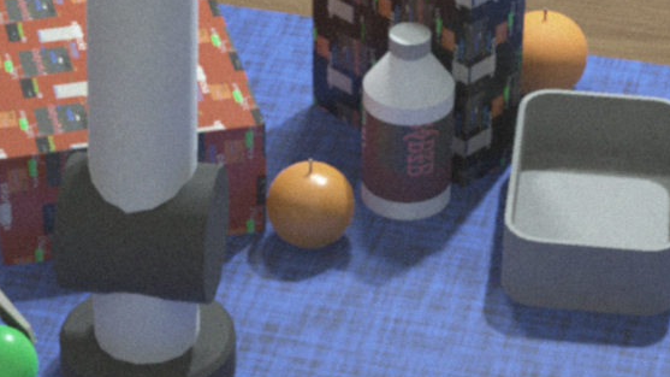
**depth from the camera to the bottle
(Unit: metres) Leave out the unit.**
1.87

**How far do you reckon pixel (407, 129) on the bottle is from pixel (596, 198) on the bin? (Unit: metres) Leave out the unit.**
0.16

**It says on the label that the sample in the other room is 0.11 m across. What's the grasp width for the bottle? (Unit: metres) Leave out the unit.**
0.07

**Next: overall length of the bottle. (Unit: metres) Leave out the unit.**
0.15

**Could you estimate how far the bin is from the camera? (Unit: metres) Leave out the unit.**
1.93

